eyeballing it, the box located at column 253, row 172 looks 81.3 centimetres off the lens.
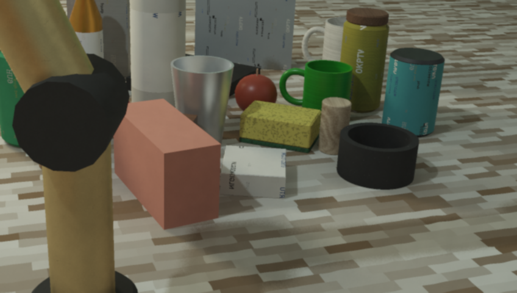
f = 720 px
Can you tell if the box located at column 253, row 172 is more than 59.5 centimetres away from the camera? Yes.
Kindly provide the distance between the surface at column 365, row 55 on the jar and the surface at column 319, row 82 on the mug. 9.1 centimetres.
